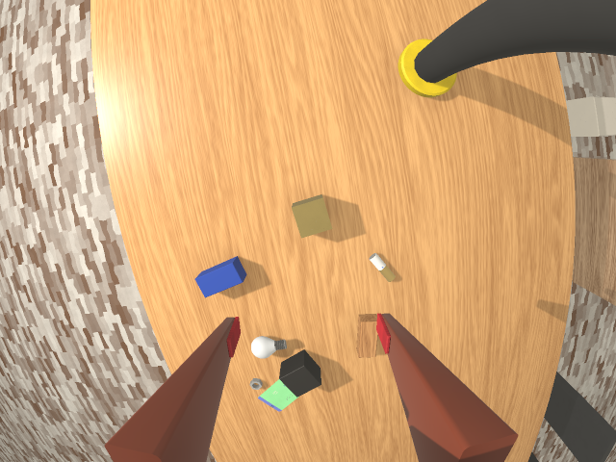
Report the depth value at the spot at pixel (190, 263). Somewhere near 49.4 centimetres.
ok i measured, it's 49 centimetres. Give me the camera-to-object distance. That's 49 centimetres.
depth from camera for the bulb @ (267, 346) That's 48.6 centimetres.
